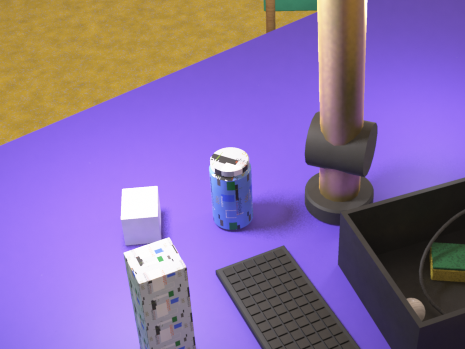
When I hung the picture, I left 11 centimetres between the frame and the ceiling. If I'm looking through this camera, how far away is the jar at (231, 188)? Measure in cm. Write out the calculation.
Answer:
Real span ~ 7.2 cm
Opposite edges: (210, 190), (251, 187)
Span in pixels = sqrt((251 - 210)**2 + (190 - 187)**2) = 41 px
Focal length ~ 810 px
Depth = focal length * real span / span in pixels = 810 * 7.2 / 41 = 142.2 cm
